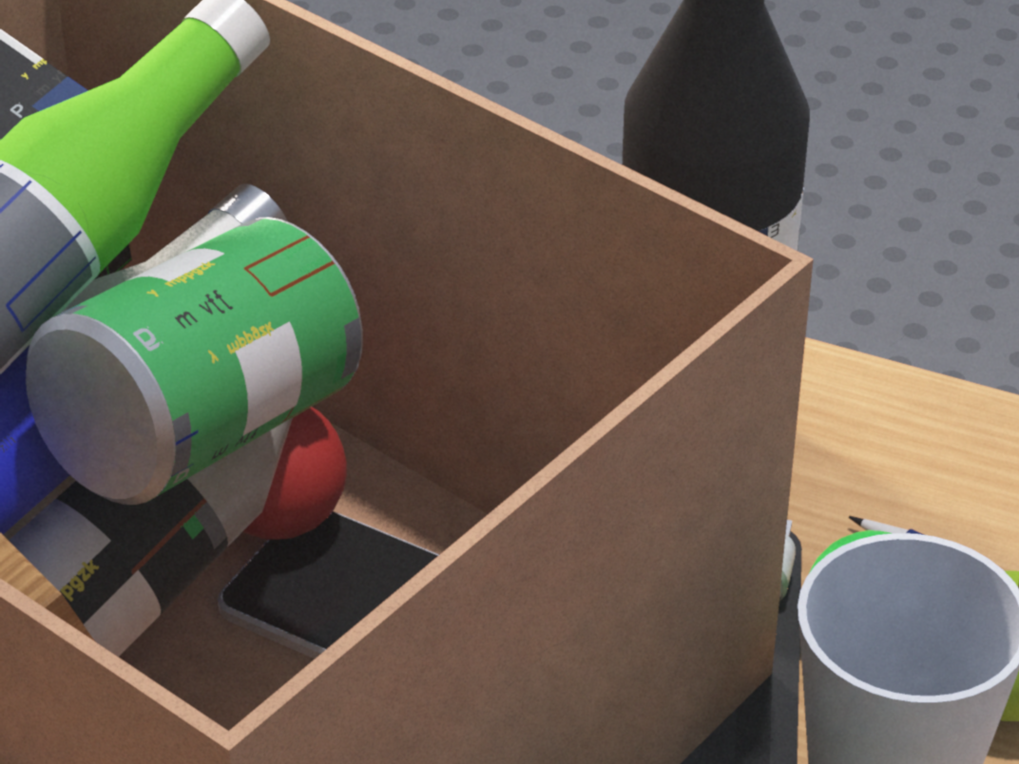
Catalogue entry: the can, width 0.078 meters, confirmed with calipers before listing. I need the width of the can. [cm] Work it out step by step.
Real span = 7.8 cm (given)
There's nothing to calculate: the width is 7.8 cm.
